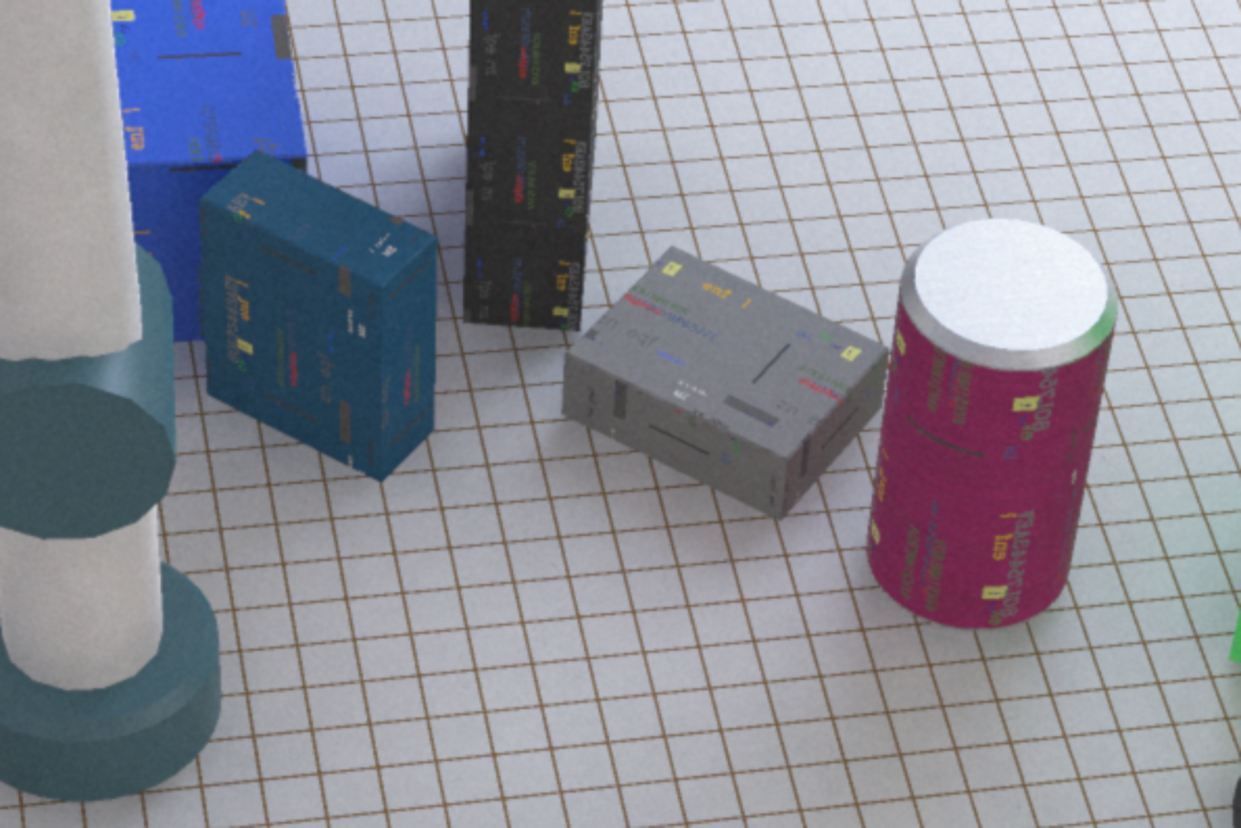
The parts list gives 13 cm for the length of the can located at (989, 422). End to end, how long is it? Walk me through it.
Real span = 13.0 cm (as stated)
There's nothing to calculate: the length is 13.0 cm.
